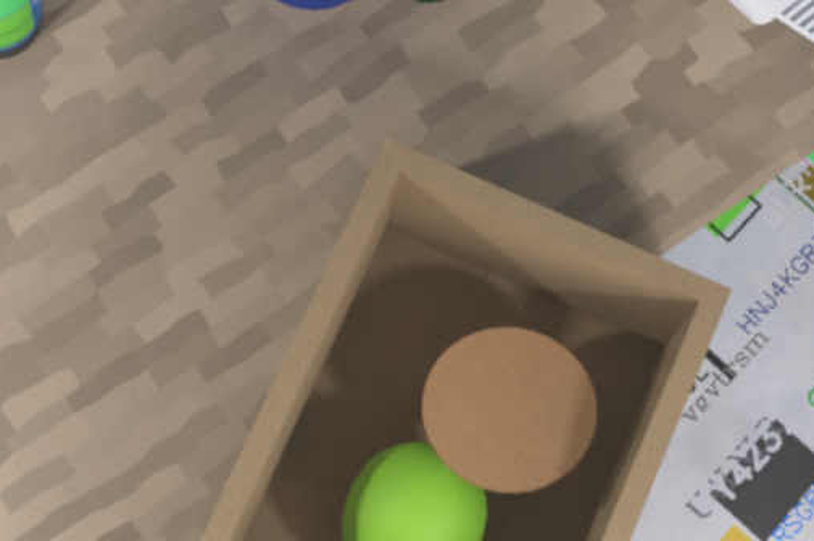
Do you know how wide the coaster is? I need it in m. Approximately 0.09 meters
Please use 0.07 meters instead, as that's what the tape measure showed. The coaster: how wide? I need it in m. 0.07 meters
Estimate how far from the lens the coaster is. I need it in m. Approximately 1.07 meters
